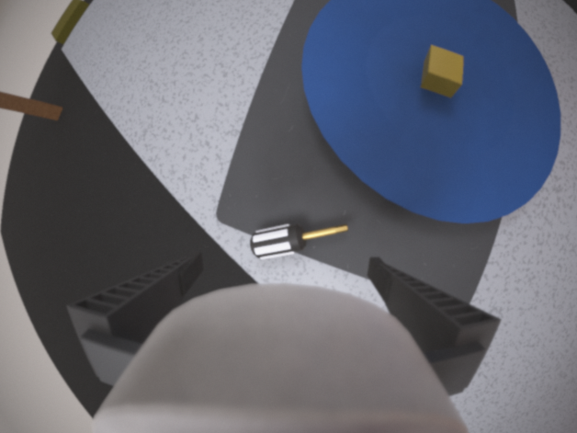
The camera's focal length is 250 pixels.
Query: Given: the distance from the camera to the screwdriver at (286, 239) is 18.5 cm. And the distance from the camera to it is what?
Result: 18.5 cm from the camera.
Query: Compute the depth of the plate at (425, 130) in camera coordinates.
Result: That's 17.1 cm.
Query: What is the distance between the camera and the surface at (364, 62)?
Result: It's 18 cm away.
